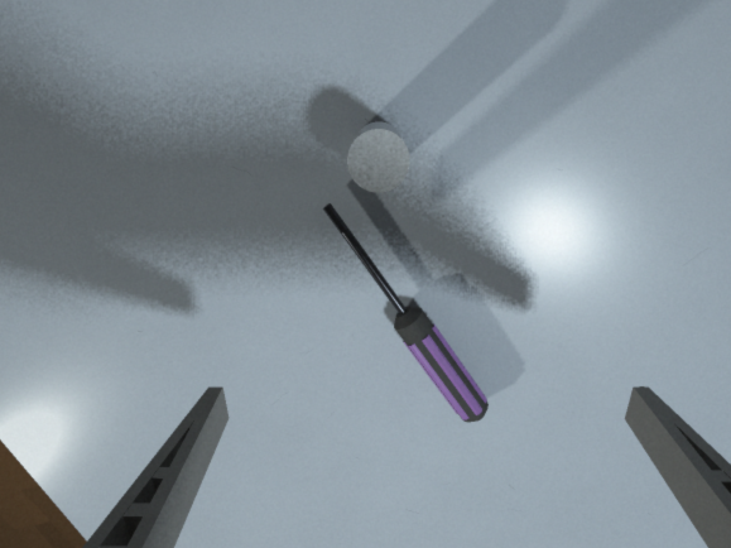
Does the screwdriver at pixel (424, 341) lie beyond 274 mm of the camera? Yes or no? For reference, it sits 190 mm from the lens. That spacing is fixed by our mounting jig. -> no
